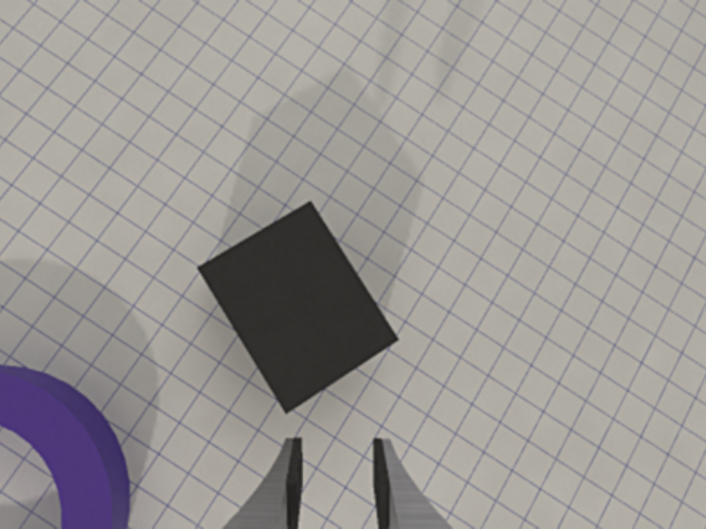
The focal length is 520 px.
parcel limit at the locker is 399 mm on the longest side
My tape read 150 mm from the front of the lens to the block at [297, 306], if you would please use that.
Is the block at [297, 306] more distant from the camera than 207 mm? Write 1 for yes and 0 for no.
0
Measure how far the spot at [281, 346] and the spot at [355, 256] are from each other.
It comes to 52 mm.
